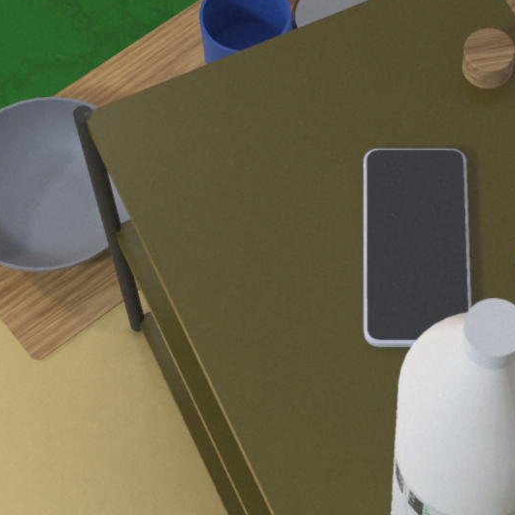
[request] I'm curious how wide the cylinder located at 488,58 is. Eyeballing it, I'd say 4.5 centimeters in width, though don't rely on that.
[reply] 3.5 centimeters, roughly.
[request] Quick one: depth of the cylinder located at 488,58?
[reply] 125.5 centimeters from the camera.
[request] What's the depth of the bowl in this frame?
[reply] 163.5 centimeters or so.
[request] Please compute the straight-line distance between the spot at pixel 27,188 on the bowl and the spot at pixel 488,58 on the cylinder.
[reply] My estimate is 55.7 centimeters.
